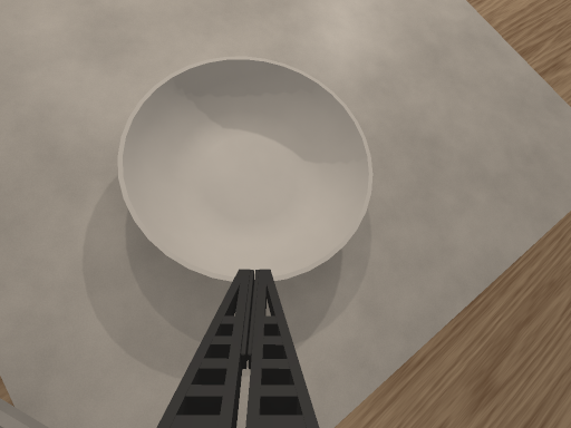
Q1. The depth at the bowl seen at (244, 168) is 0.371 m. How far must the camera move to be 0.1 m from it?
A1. 0.271 m

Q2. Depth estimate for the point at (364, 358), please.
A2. ~0.33 m

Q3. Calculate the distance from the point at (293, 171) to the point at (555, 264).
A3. ~0.328 m

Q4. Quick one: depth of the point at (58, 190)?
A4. ~0.336 m

